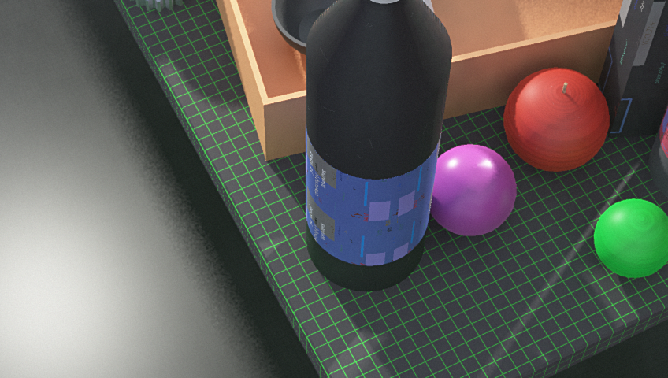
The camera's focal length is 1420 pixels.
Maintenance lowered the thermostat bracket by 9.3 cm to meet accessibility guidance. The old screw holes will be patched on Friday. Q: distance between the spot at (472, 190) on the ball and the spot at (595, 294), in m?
As the crow flies, the spot at (472, 190) on the ball to the spot at (595, 294) is 0.122 m.
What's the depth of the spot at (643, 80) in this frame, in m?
Measured from the camera, the spot at (643, 80) is 1.038 m away.
